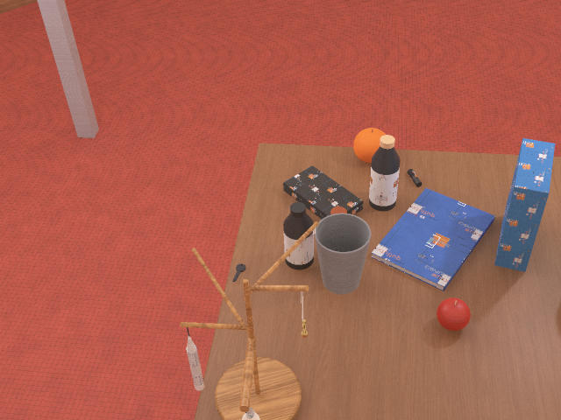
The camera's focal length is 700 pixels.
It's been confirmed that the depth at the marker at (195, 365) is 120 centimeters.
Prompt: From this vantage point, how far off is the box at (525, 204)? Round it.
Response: 141 centimeters

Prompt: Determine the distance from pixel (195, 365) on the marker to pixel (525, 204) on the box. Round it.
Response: 73 centimeters

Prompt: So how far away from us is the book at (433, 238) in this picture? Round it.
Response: 160 centimeters

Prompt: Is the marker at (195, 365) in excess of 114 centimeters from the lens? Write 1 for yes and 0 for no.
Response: 1

